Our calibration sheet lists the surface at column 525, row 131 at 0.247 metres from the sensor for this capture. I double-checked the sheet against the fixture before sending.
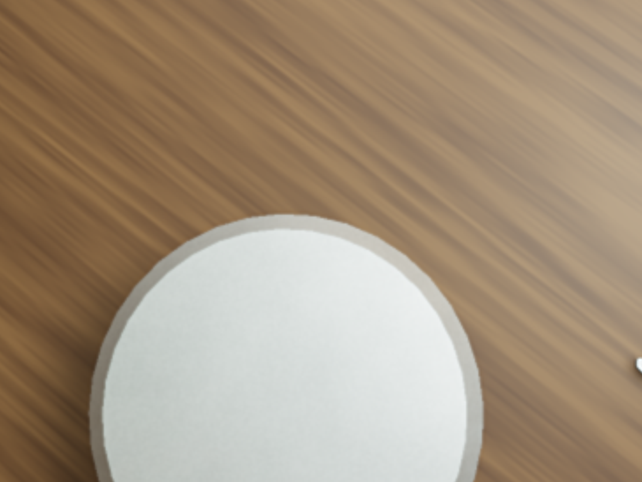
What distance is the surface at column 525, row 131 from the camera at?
0.247 metres
